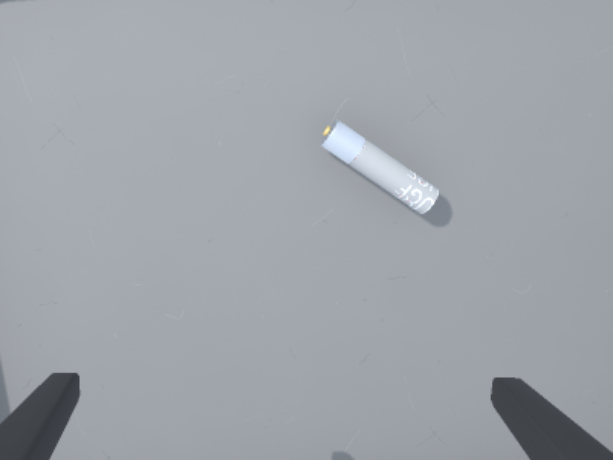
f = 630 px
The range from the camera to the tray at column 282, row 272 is 23.4 cm.
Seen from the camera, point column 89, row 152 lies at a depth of 21.6 cm.
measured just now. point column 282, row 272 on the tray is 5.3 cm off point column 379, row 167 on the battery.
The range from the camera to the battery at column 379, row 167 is 21.4 cm.
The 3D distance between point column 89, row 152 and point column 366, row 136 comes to 9.7 cm.
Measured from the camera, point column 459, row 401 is 25.3 cm away.
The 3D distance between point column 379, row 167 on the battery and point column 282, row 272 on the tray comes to 5.3 cm.
